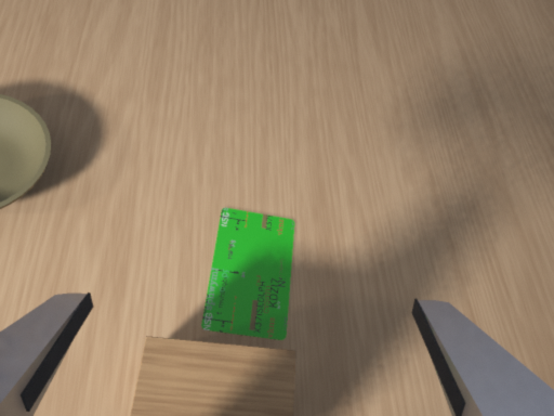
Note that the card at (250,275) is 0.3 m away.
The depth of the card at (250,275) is 0.3 m.
